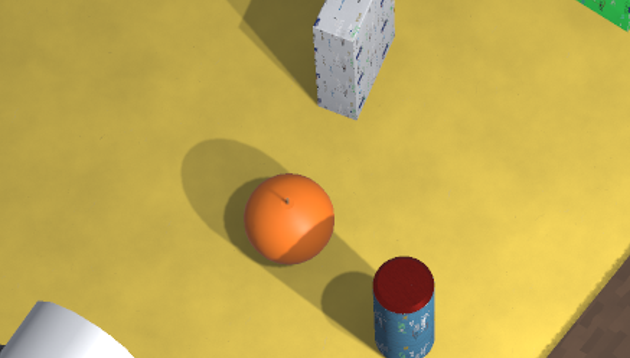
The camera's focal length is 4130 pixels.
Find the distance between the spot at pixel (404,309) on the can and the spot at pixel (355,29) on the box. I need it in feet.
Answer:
0.8
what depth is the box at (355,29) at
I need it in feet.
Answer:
11.8
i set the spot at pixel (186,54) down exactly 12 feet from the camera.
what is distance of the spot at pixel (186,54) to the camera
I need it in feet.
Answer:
12
